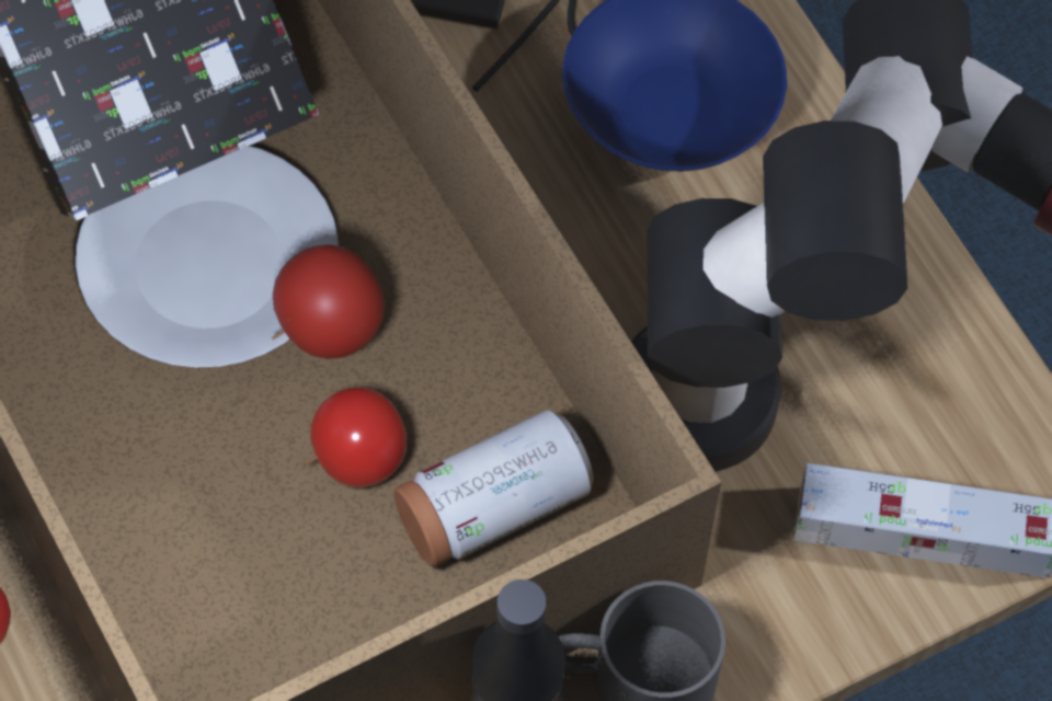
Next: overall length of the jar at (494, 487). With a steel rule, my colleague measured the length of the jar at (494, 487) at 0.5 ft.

0.5 ft

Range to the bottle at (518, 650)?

approximately 6.3 ft

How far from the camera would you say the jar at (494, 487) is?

approximately 7 ft

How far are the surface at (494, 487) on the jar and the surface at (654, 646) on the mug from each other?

approximately 0.6 ft

